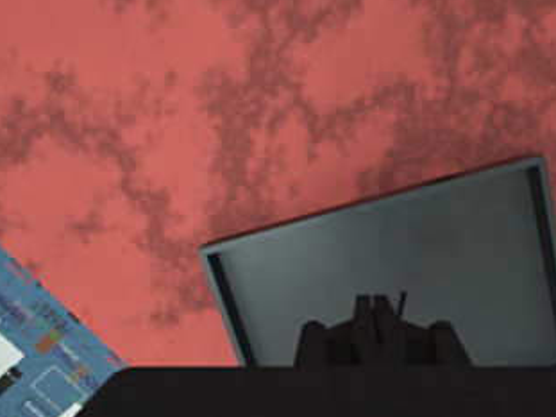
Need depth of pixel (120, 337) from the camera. Around 297 mm.
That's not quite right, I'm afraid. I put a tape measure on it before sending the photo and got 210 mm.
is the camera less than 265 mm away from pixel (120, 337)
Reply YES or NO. YES
